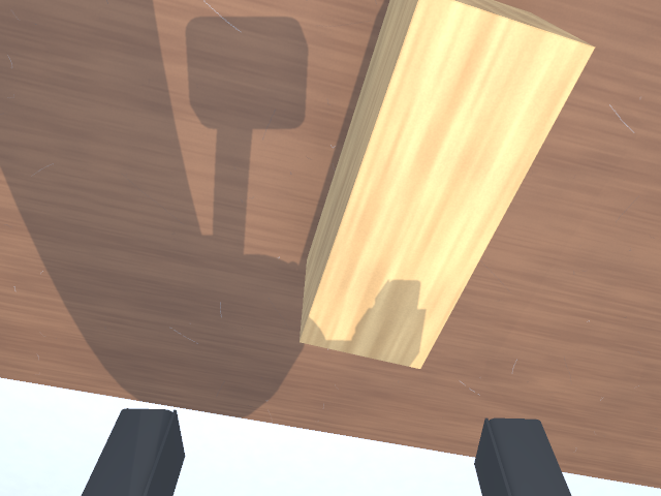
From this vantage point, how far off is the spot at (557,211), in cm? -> 26.8 centimeters
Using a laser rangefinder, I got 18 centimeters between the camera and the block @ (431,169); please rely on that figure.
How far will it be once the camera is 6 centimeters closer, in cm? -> 12 centimeters
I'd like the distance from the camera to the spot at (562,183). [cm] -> 25.3 centimeters
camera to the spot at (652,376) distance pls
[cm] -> 32.4 centimeters
